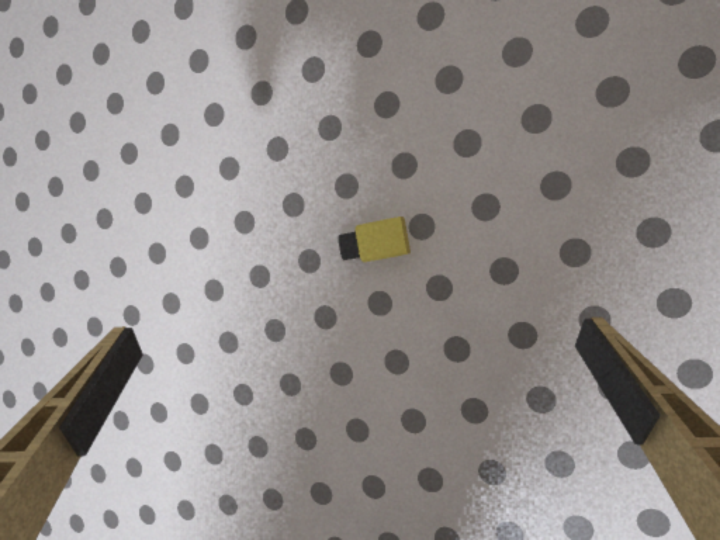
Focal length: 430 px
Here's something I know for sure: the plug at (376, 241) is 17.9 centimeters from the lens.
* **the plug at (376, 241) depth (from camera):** 17.9 centimeters
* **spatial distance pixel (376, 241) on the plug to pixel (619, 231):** 9.3 centimeters
